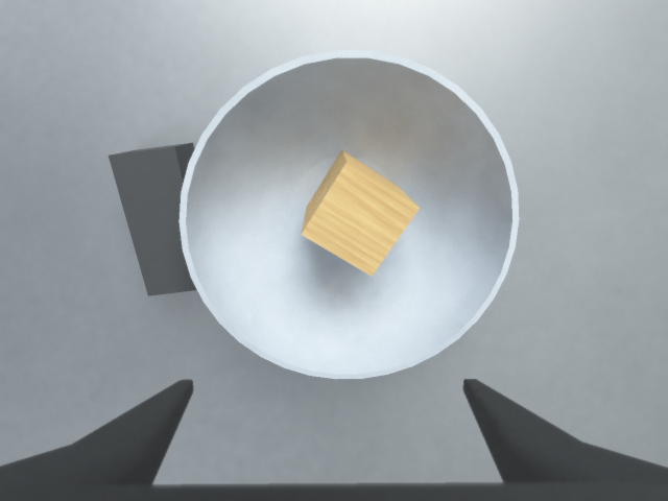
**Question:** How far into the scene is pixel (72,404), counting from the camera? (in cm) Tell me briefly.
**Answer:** Its depth is about 28.9 cm.

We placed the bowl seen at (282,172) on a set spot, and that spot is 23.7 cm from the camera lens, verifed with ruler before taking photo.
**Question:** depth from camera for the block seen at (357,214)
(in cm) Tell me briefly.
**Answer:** It's 18.7 cm away.

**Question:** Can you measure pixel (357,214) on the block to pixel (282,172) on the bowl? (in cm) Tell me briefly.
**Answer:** Straight line: 7 cm.

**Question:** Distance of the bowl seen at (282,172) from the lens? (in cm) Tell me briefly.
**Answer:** 23.7 cm, going by the figure you gave.

